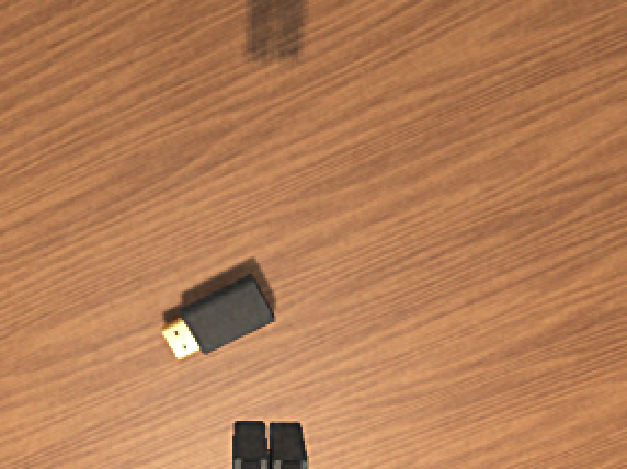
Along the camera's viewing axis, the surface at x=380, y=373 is 0.264 meters out.
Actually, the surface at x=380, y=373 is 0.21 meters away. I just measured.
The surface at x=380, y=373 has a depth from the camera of 0.21 meters.
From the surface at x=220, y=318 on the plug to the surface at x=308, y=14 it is 0.099 meters.
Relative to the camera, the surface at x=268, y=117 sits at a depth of 0.183 meters.
